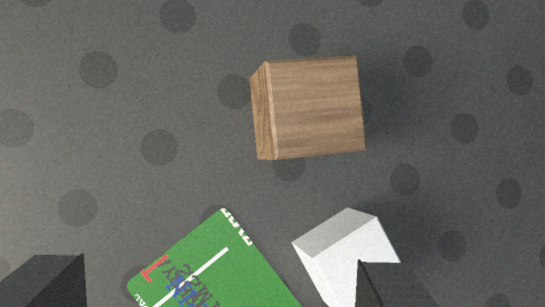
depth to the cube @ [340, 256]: 16.2 cm
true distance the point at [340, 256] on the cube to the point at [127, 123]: 10.5 cm
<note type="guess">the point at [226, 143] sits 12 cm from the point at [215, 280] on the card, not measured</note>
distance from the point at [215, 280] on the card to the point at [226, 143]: 6.1 cm
